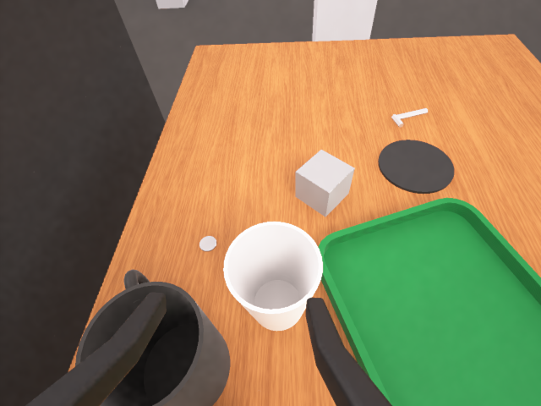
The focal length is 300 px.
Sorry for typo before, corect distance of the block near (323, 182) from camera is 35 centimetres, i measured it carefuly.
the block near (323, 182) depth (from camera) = 35 centimetres
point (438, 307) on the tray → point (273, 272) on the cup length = 17.1 centimetres
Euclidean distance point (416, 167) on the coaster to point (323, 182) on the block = 15.8 centimetres
